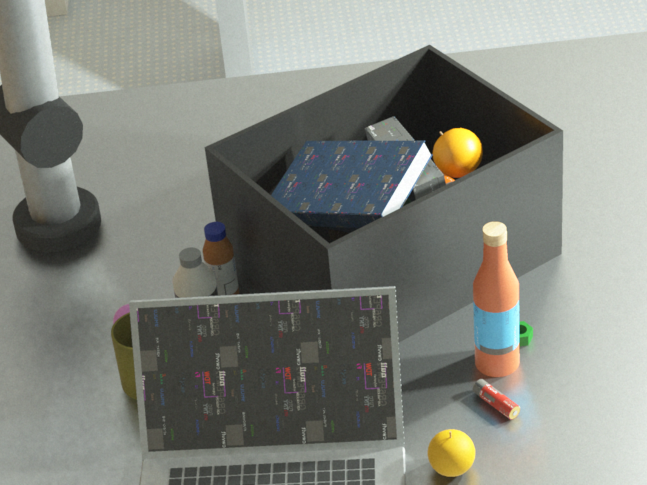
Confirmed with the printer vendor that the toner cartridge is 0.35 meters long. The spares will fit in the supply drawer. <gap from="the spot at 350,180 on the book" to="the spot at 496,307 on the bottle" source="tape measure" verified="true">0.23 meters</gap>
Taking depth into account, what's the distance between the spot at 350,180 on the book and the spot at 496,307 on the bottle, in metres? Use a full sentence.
In the real scene, the spot at 350,180 on the book and the spot at 496,307 on the bottle are separated by 0.23 meters, point to point.
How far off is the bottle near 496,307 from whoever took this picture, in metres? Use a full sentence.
The camera is separated from the bottle near 496,307 by 1.79 meters.
